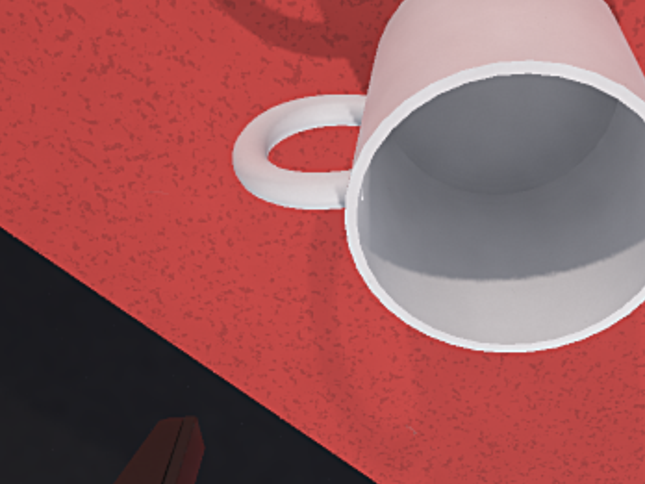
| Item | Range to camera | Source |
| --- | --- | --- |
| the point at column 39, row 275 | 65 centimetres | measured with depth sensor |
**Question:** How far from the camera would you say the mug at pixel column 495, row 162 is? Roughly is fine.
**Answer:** 23 centimetres

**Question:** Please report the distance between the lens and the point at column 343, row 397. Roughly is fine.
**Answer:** 30 centimetres

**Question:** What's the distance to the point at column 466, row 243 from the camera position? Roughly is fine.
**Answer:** 21 centimetres

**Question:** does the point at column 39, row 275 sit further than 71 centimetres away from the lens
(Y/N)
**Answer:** N

